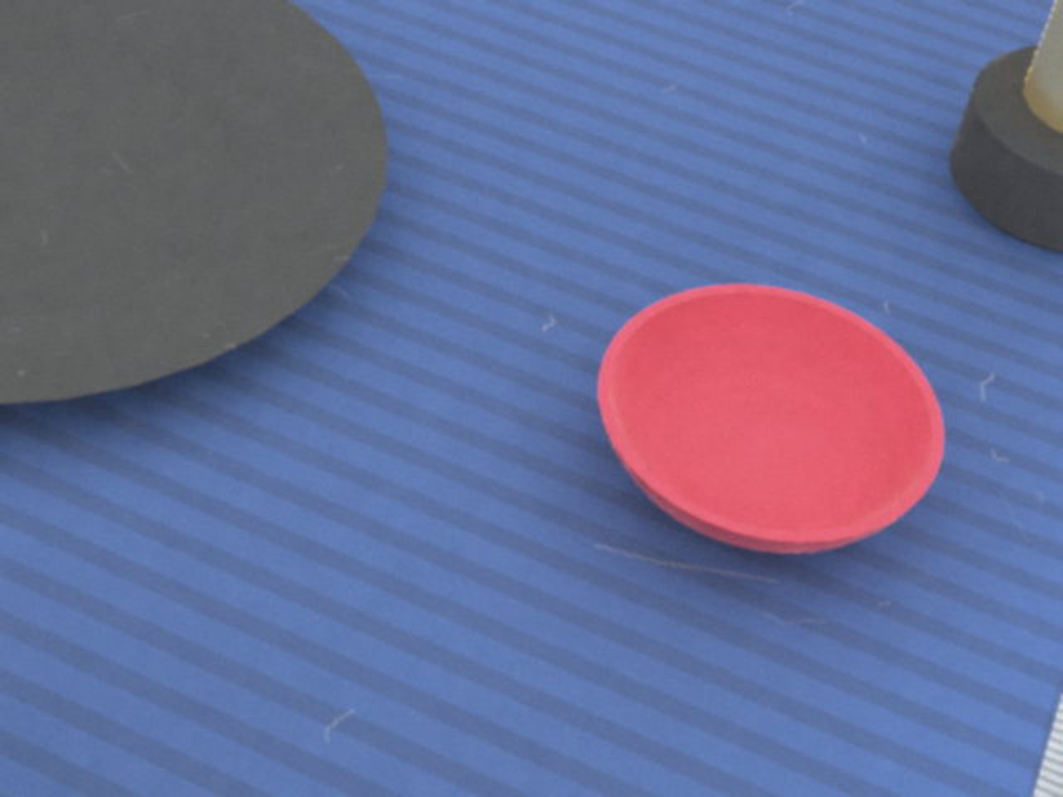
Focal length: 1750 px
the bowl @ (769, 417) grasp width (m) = 0.088
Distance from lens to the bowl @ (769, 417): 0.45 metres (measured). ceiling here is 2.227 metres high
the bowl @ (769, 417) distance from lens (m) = 0.45
